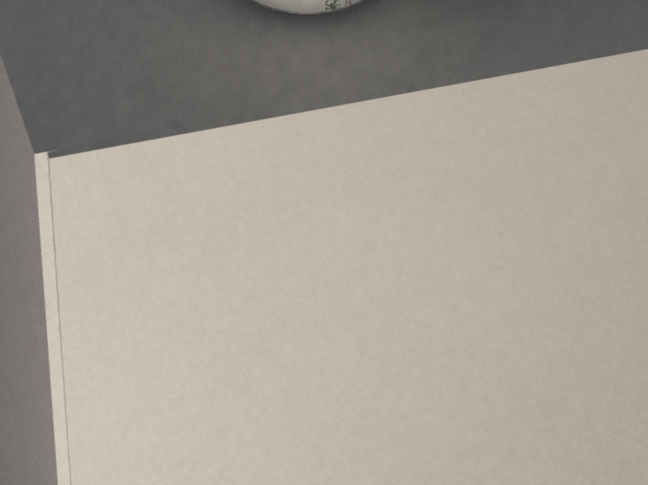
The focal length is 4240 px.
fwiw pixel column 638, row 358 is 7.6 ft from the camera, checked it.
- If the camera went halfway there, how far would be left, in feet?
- 3.8 ft
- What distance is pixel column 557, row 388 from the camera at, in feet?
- 7.6 ft
